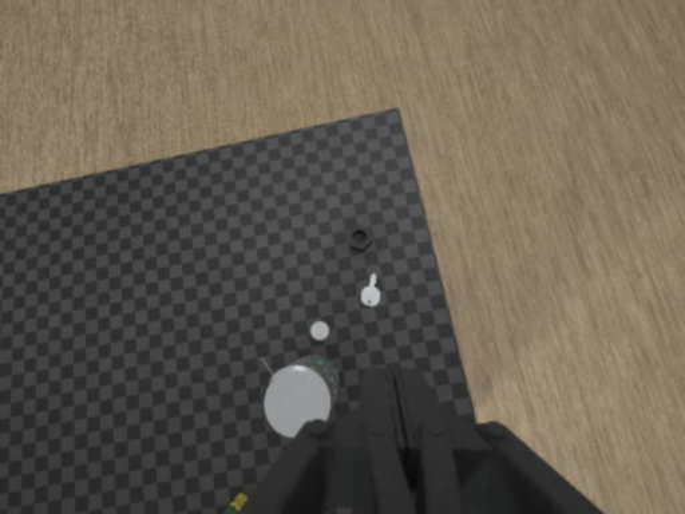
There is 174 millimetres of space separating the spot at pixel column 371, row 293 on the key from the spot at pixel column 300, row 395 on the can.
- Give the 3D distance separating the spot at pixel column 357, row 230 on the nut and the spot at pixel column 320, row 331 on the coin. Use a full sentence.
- The vector from the spot at pixel column 357, row 230 on the nut to the spot at pixel column 320, row 331 on the coin has a length of 153 millimetres.
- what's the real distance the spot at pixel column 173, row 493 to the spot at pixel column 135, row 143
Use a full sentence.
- The straight-line distance between the spot at pixel column 173, row 493 and the spot at pixel column 135, row 143 is 1677 millimetres.
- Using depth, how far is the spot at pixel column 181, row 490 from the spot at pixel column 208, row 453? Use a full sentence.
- Going straight from the spot at pixel column 181, row 490 to the spot at pixel column 208, row 453 covers 58 millimetres.
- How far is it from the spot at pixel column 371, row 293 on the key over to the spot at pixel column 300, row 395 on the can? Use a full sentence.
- Between the spot at pixel column 371, row 293 on the key and the spot at pixel column 300, row 395 on the can, the distance is 174 millimetres.
